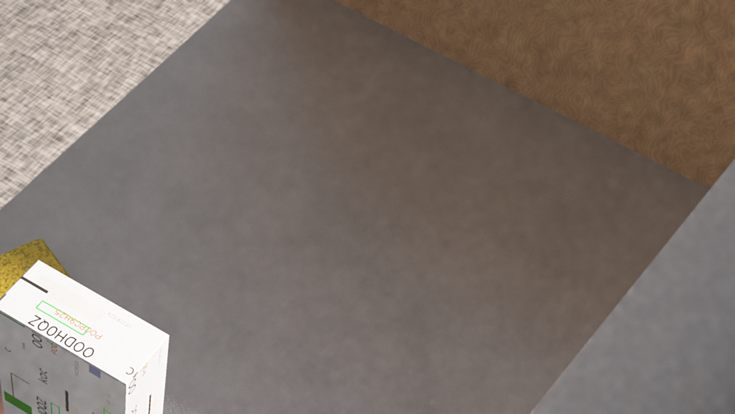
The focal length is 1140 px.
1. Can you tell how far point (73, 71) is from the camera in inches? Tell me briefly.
Estimated at 90.4 inches.
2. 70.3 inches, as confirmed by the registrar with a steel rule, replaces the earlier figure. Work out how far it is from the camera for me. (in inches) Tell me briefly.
Based on your figure, 70.3 inches.
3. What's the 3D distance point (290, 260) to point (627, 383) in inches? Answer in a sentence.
I get 18.1 inches.
